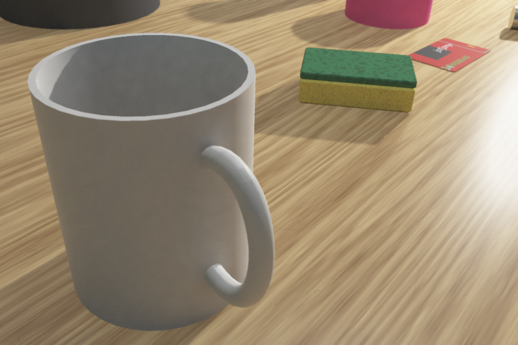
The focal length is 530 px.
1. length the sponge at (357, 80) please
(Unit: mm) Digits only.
92
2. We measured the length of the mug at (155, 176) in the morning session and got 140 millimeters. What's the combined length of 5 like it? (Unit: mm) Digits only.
700
